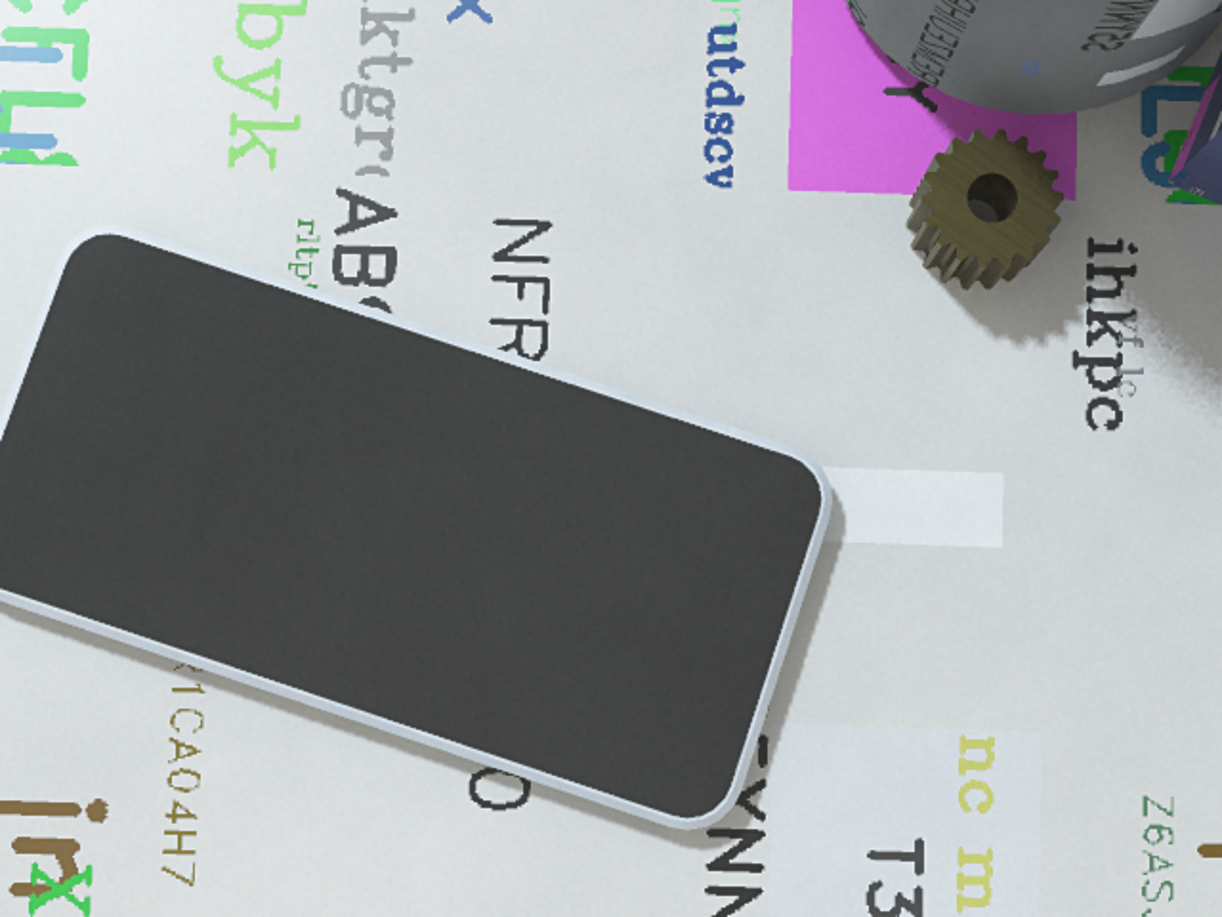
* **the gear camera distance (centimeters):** 40.2
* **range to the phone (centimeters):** 39.9
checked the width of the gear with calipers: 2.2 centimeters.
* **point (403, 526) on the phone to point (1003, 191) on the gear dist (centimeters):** 11.2
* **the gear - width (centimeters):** 2.2
